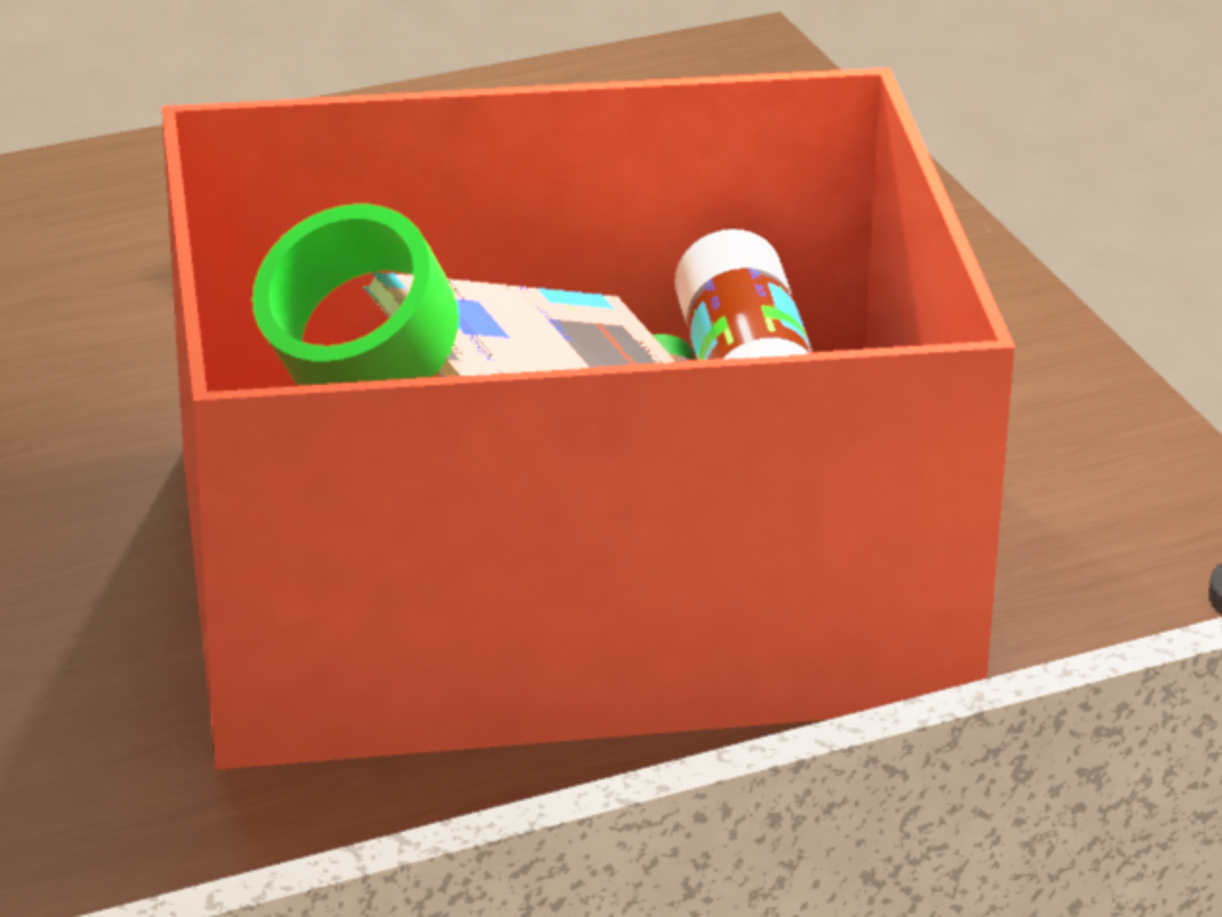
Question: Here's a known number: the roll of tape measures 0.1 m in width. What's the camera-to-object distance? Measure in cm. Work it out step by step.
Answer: Real size ~ 10.0 cm (your figure)
Edge pixels: (253, 300), (450, 287)
Apparent size = sqrt((450 - 253)**2 + (300 - 287)**2) = 197 px
Focal length ~ 3810 px
Distance = focal length * real size / apparent size = 3810 * 10.0 / 197 = 193.4 cm
